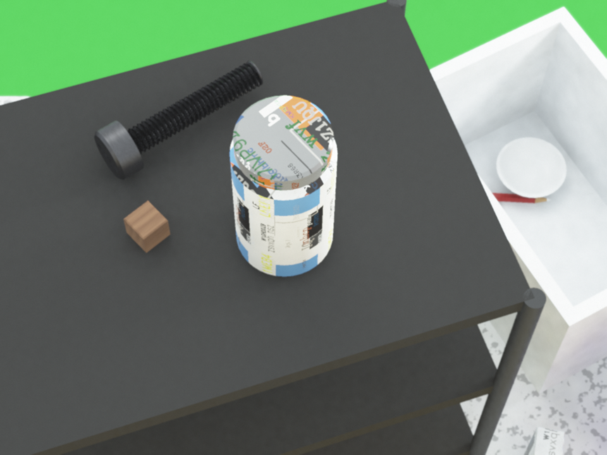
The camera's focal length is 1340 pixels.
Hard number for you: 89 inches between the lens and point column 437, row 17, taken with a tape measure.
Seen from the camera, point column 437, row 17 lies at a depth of 89 inches.
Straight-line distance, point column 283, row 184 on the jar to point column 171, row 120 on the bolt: 5.7 inches.
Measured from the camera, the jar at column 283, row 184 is 26.8 inches away.
